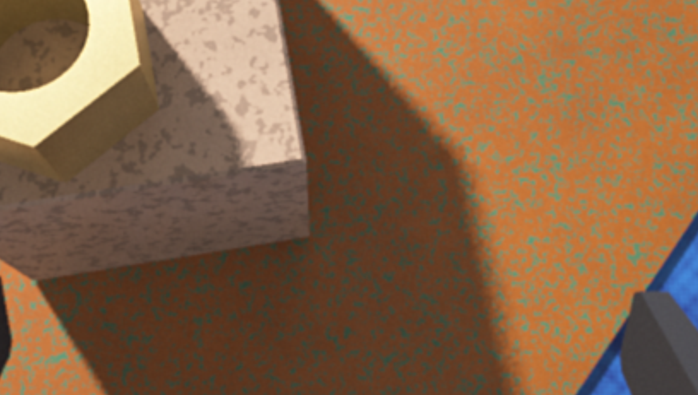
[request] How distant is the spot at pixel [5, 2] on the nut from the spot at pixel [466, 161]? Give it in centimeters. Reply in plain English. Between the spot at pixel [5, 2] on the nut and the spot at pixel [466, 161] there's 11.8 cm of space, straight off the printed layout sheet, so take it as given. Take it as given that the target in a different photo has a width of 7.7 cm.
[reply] According to the information above, 11.8 cm.
